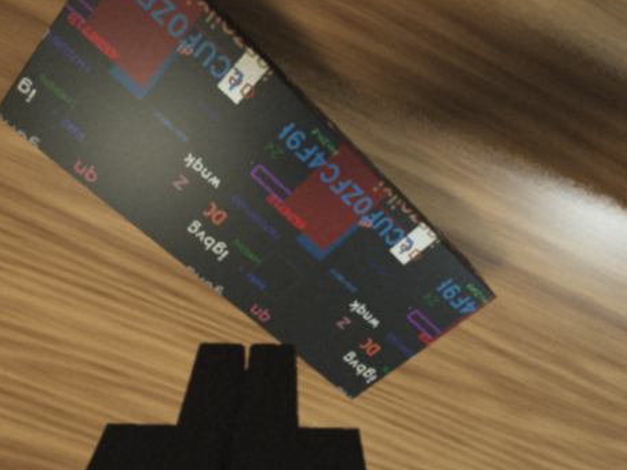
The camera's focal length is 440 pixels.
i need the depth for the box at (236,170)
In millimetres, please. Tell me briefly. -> 202mm, roughly.
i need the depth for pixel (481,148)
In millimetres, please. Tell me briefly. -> Its depth is about 246mm.
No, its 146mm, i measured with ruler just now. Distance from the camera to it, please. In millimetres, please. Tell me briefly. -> The camera is 146mm from pixel (481,148).
